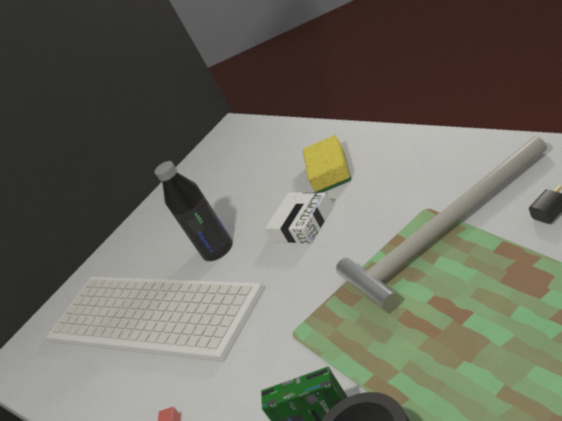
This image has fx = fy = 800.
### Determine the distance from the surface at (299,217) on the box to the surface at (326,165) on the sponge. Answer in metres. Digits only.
0.114

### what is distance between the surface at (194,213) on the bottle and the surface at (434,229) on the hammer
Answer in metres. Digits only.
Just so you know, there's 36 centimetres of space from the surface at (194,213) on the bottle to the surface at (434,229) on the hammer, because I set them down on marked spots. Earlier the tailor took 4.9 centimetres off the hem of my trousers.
0.36

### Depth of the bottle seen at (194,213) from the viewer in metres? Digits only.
1.186

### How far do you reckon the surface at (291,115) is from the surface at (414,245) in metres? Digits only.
1.802

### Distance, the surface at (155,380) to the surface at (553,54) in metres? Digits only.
1.765

